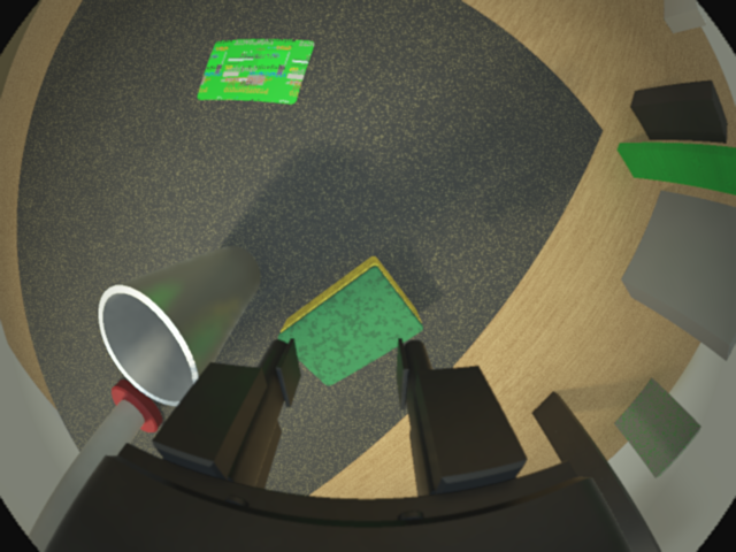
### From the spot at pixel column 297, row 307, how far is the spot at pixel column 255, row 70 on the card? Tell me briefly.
Just about 18.8cm.

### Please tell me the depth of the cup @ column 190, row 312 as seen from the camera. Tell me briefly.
Maybe 9.7cm.

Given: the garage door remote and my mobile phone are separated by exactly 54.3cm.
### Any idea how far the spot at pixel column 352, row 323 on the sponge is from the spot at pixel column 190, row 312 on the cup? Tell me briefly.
approx 10.6cm

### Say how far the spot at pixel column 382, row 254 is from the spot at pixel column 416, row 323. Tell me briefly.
About 5.5cm apart.

